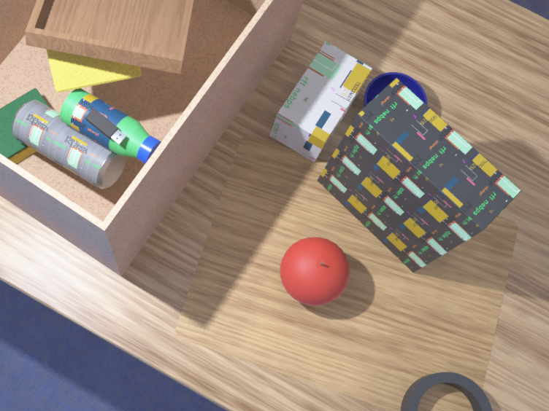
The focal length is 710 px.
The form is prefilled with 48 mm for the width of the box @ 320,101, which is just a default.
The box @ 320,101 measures 68 mm across.
